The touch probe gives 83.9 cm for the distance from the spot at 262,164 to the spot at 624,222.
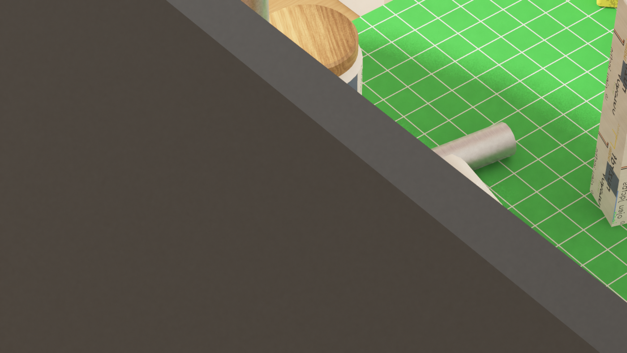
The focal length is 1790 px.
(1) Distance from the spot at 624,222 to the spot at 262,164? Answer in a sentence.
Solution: The spot at 262,164 and the spot at 624,222 are 83.9 cm apart.
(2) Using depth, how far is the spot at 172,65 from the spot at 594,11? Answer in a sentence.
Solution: From the spot at 172,65 to the spot at 594,11 it is 103.2 cm.
